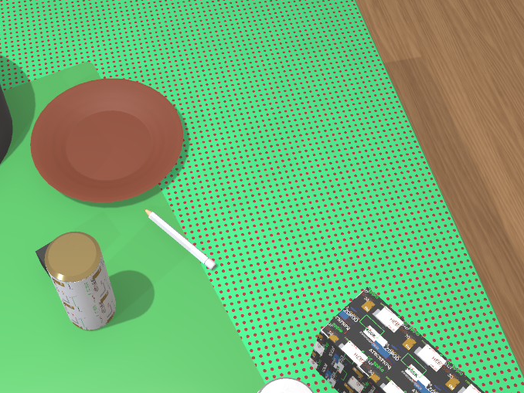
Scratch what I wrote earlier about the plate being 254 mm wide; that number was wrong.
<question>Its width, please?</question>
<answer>185 mm</answer>
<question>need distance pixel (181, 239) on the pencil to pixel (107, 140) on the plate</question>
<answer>172 mm</answer>
